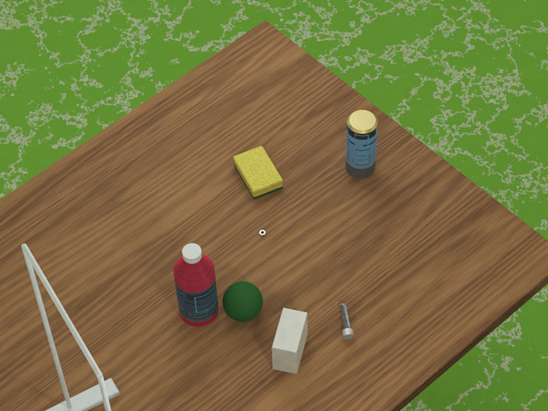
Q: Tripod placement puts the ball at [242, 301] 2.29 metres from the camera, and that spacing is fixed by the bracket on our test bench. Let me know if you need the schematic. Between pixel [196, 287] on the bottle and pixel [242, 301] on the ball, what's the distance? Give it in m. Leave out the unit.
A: 0.09
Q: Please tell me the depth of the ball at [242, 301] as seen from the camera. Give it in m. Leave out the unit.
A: 2.29
